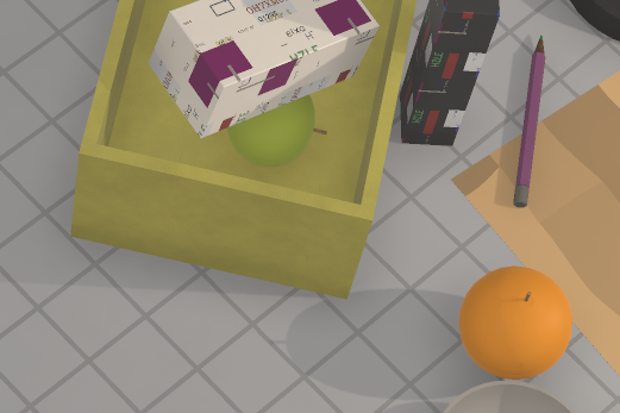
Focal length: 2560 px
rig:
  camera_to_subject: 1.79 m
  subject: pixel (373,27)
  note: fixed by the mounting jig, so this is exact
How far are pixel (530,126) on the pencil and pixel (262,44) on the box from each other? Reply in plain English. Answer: It comes to 0.25 m.
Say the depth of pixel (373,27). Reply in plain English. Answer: 1.79 m.
